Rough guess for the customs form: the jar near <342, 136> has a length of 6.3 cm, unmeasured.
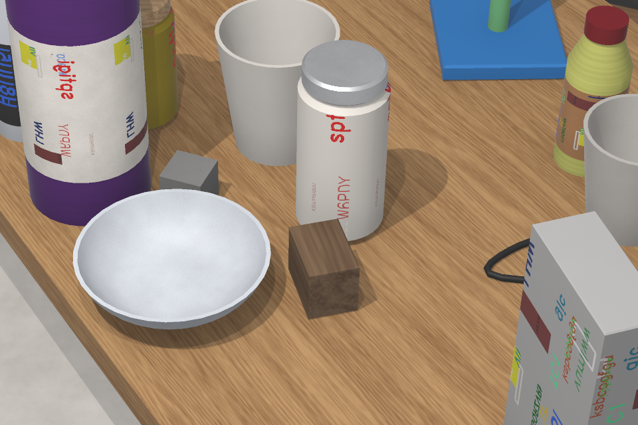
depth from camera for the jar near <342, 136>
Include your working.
Real size ≈ 12.3 cm
Edges: (336, 218), (347, 40)
Size in the image = √((347 − 336)² + (218 − 40)²) = 178 px
Focal length ≈ 1610 px
Depth = focal length × real size / size in the image = 1610 × 12.3 / 178 = 111.3 cm
